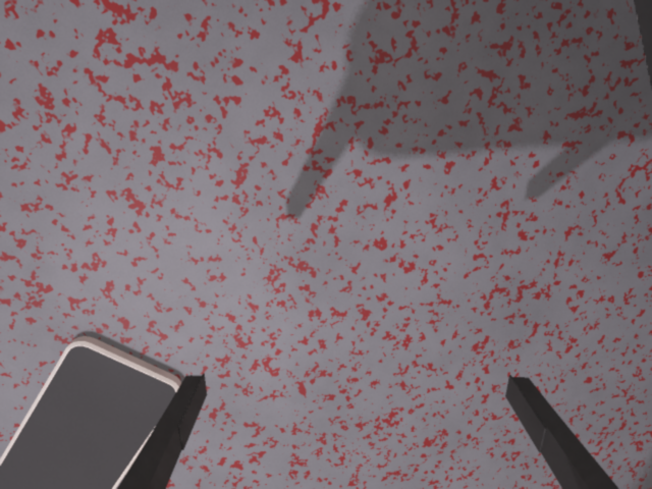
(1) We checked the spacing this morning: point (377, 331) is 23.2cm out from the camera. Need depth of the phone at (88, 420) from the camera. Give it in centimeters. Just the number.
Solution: 22
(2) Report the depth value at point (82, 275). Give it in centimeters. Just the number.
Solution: 20.1
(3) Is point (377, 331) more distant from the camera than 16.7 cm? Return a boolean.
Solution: True
